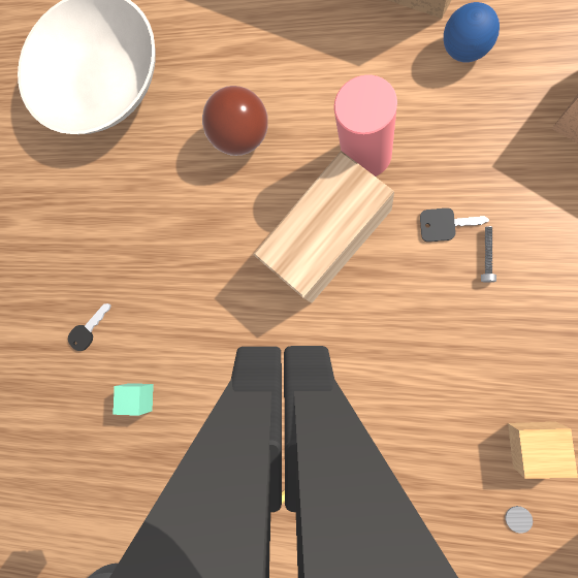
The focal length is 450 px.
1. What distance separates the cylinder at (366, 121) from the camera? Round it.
roughly 31 cm
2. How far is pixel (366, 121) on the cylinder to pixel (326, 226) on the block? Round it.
roughly 8 cm
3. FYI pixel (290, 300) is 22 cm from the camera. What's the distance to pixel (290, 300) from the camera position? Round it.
22 cm
